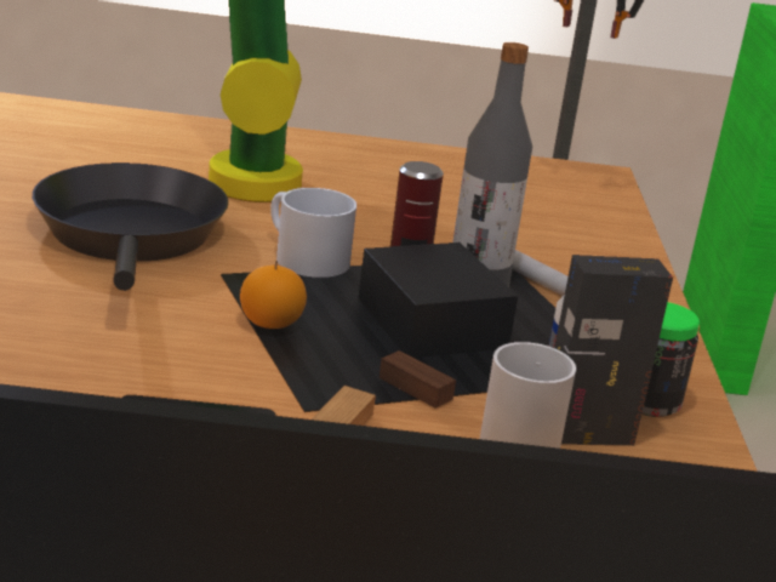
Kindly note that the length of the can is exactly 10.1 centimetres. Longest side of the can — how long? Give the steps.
Real size ≈ 10.1 cm (from the question)
So the length is 10.1 cm.
